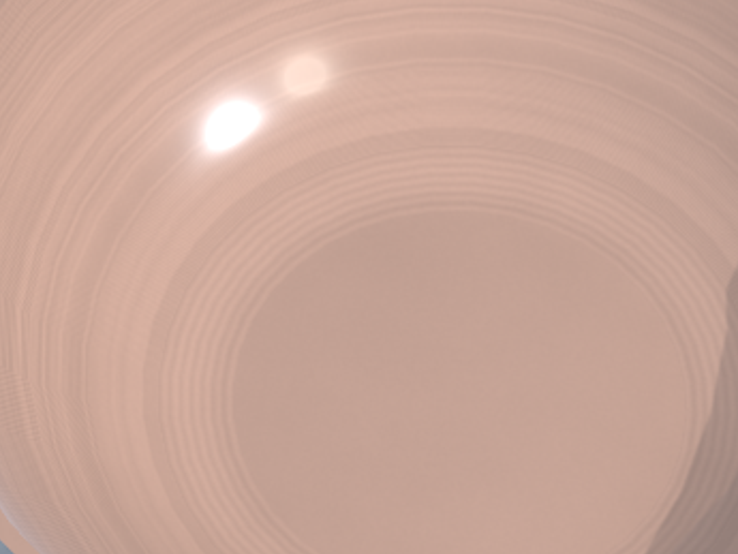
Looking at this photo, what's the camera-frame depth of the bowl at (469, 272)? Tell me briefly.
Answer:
0.999 m.
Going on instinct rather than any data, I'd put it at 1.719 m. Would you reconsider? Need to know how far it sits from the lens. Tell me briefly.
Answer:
I'd say 0.999 m.
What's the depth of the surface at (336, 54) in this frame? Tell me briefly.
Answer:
About 1.008 m from the camera.
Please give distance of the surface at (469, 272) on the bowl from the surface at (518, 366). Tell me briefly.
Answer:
Somewhere around 0.02 m.
